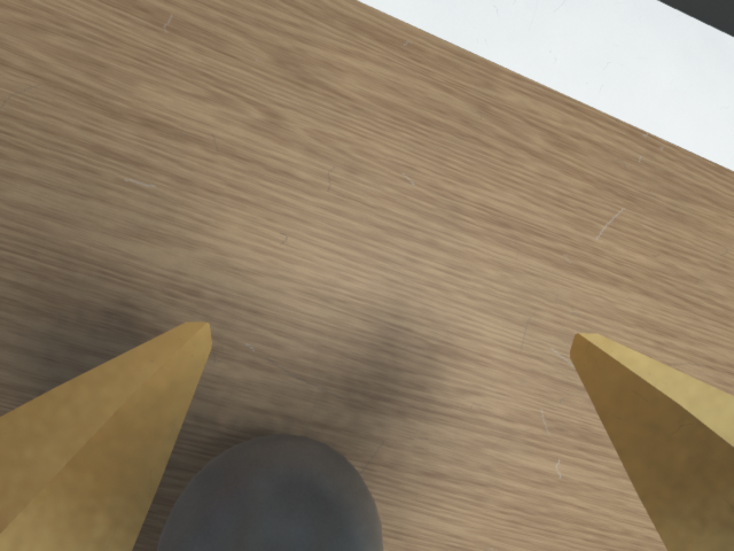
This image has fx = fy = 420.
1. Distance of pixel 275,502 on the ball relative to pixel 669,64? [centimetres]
28.2
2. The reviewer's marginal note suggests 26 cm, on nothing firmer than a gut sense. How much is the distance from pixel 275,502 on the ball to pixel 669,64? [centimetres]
28.2
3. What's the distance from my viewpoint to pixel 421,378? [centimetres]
18
